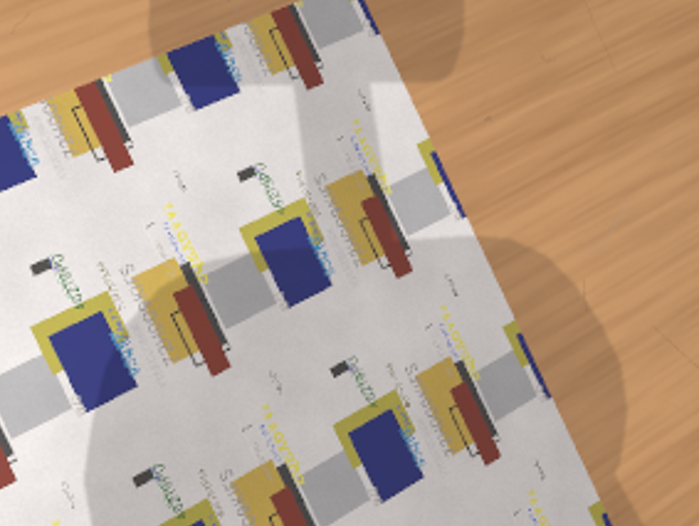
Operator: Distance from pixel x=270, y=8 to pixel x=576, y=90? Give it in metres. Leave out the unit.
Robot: 0.112
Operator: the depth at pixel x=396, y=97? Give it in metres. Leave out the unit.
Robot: 0.279
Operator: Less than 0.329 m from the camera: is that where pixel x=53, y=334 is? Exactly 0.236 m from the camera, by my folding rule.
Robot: yes
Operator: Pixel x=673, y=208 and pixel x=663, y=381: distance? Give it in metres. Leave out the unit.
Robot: 0.061
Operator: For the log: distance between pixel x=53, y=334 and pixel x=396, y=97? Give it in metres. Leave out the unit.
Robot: 0.129
